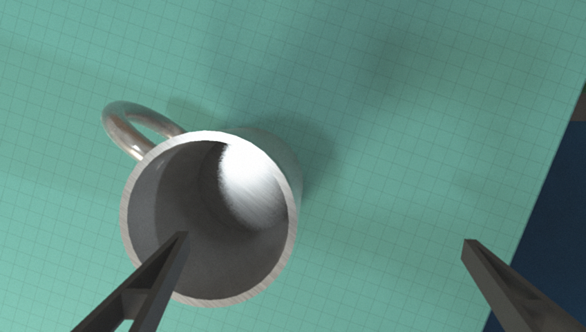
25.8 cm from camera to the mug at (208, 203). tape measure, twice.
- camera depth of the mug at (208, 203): 25.8 cm.
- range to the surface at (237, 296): 16 cm.
